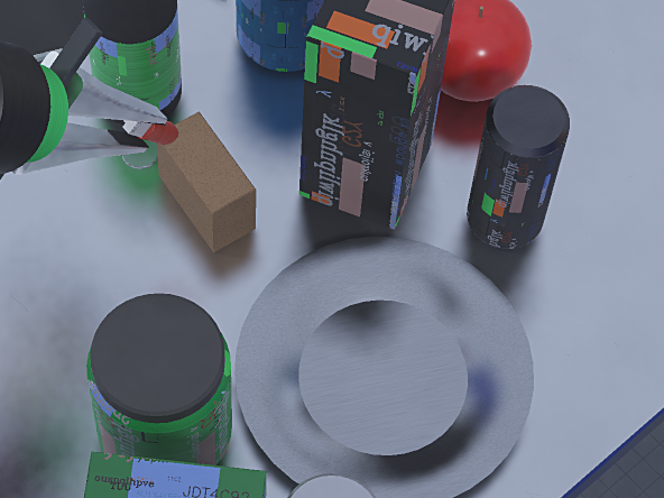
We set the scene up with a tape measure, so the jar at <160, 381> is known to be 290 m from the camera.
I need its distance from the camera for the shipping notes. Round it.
Roughly 1.2 m. The 290 m figure must have the wrong number or unit.
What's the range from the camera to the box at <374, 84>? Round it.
1.2 m
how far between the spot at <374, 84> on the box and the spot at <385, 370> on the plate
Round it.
0.2 m
